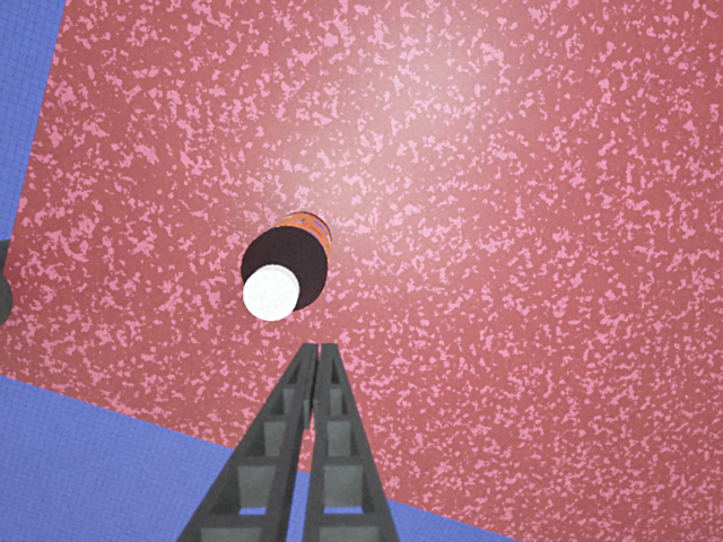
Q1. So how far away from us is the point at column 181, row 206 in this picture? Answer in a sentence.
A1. The depth of the point at column 181, row 206 is 39.6 centimetres.

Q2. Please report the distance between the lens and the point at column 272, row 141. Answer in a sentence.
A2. The camera sees the point at column 272, row 141 at a depth of 38.6 centimetres.

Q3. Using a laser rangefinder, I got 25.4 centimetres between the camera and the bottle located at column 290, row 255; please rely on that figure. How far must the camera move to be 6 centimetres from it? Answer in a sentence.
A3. That comes to 19.4 centimetres.

